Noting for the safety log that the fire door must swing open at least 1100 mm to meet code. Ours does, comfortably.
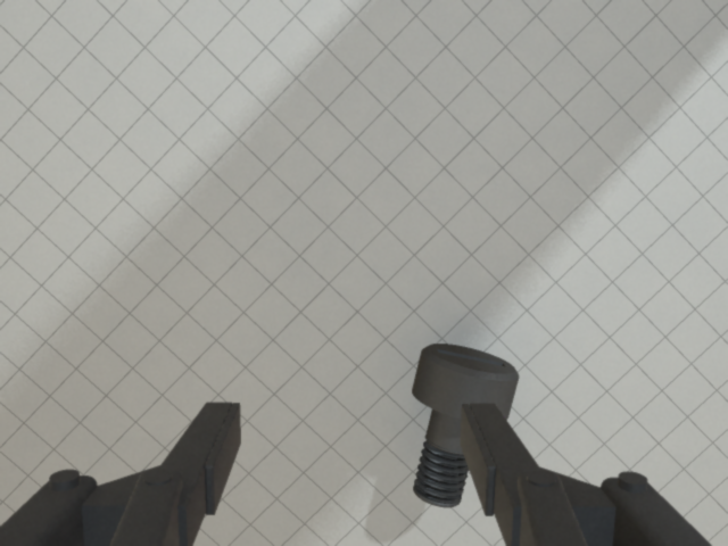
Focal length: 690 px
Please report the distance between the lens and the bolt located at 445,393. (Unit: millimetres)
199 mm.
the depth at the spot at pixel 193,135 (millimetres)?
215 mm.
